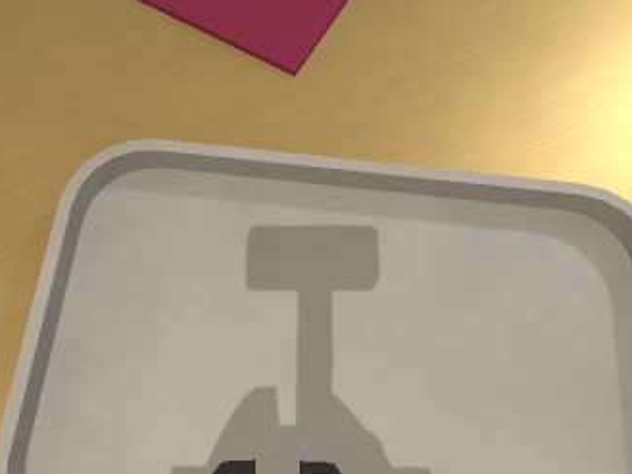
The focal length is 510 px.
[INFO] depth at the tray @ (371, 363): 22 centimetres
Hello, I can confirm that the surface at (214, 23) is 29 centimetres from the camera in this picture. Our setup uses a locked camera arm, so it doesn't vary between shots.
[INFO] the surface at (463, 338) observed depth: 22 centimetres
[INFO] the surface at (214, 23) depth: 29 centimetres
